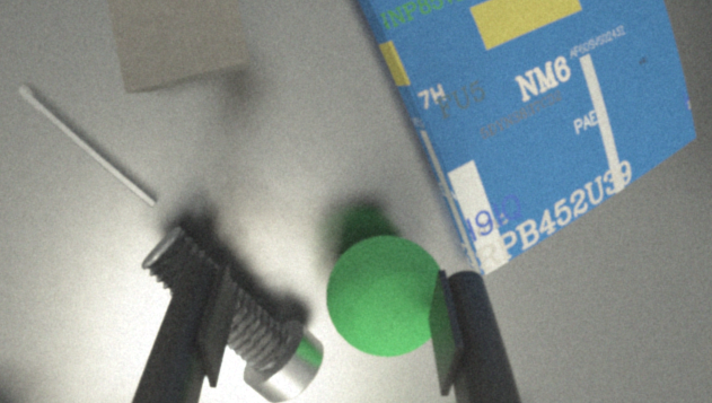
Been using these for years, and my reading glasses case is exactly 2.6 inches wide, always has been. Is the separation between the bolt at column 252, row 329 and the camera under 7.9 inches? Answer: Yes.
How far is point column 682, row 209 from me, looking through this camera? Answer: About 8.8 inches from the camera.
